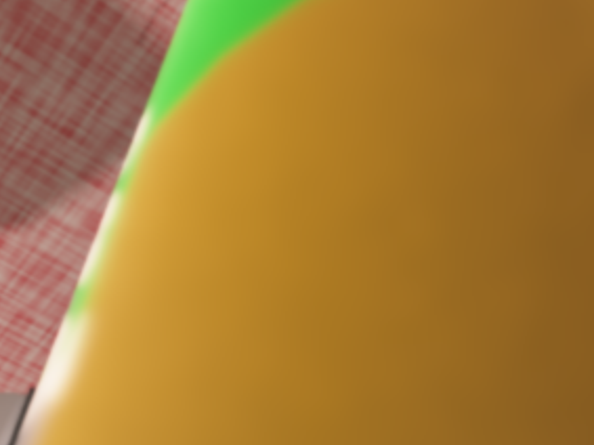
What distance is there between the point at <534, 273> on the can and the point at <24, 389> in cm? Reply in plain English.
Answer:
19 cm or so.
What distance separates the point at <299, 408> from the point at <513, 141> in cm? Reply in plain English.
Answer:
Close to 0.9 cm.
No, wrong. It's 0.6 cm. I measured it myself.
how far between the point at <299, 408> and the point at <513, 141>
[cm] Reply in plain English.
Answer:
Straight line: 0.6 cm.
